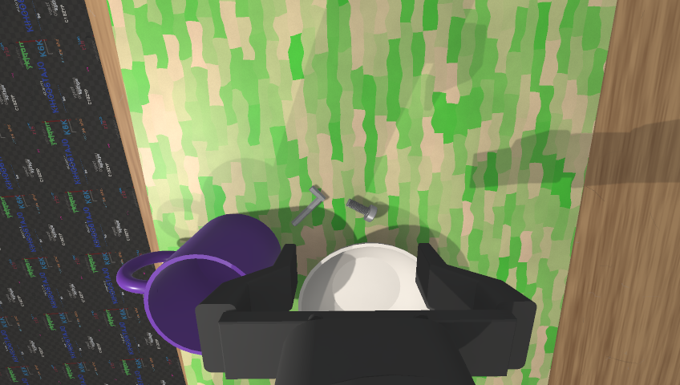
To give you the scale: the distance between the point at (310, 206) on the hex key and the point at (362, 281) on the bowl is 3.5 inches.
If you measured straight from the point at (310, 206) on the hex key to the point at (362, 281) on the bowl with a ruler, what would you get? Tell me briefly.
It's 3.5 inches.
